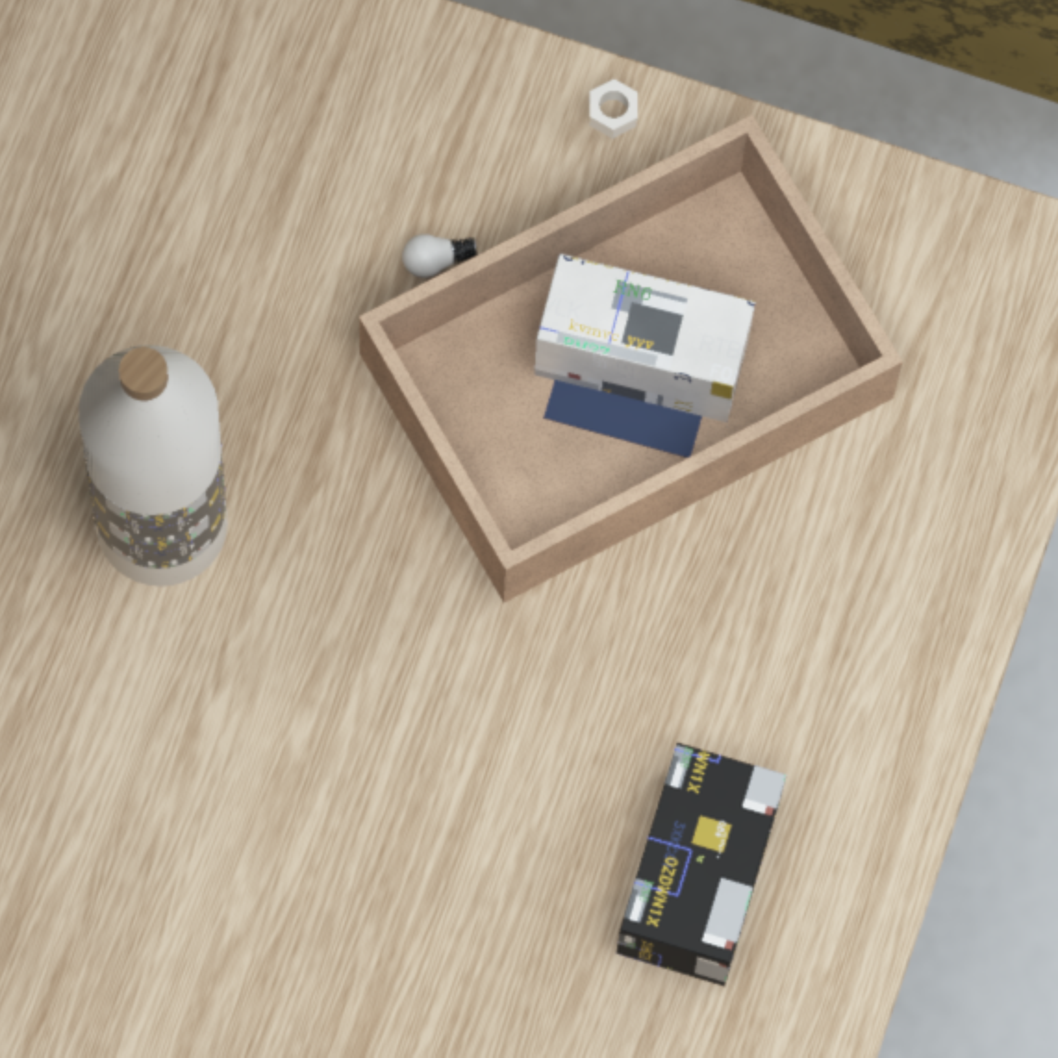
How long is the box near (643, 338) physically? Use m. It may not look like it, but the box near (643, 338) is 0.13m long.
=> 0.13
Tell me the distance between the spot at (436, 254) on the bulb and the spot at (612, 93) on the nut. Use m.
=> 0.17
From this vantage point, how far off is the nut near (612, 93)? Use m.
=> 3.85
